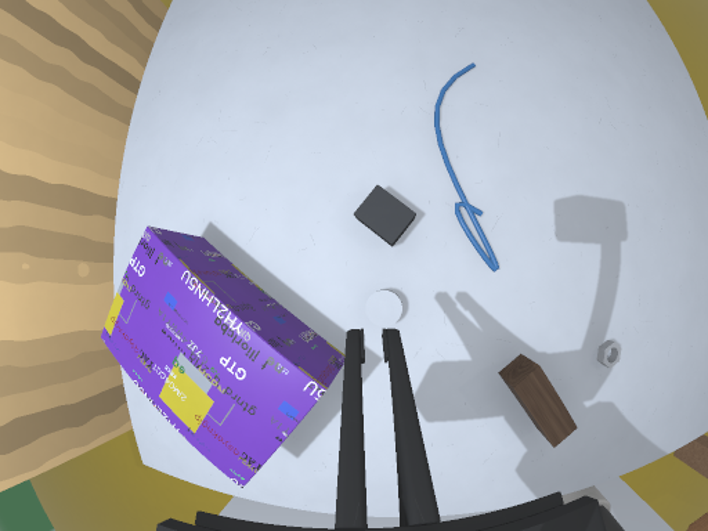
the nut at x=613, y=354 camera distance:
9.4 in
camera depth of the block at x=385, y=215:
10.3 in
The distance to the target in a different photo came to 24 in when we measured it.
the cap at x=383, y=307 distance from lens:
10.6 in
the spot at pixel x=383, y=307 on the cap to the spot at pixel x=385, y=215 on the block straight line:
3.2 in
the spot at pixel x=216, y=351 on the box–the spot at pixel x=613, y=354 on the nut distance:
15.4 in
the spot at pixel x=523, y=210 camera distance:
10.6 in
